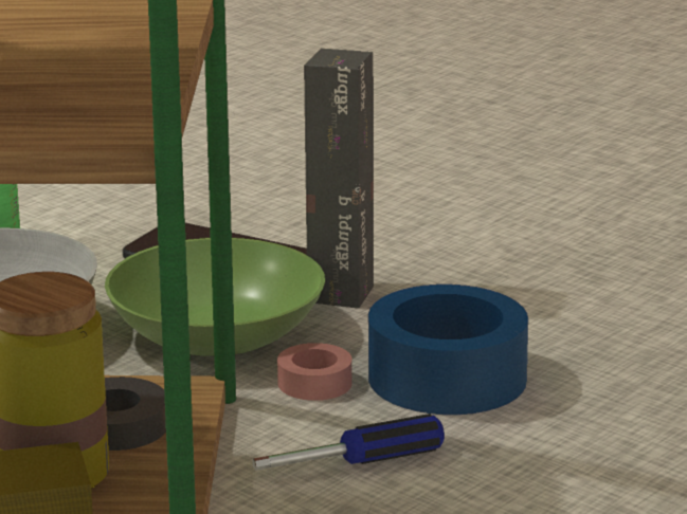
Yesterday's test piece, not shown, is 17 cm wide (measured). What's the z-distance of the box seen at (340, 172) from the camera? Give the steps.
Real size ≈ 5.1 cm
Endpoints: (306, 178), (373, 178)
Size in pixels = 373 − 306 = 67 px
Focal length ≈ 2050 px
Depth = focal length × real size / size in pixels = 2050 × 5.1 / 67 = 156.0 cm
